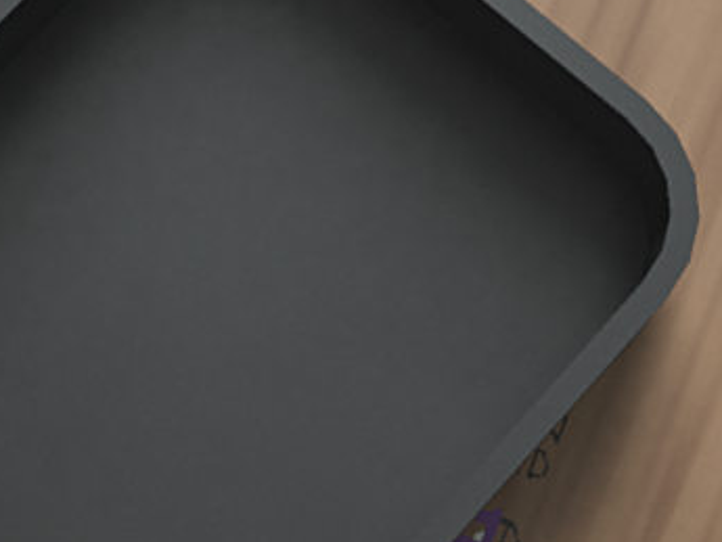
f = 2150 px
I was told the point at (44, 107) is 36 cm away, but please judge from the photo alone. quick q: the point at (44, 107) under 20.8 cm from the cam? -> No.
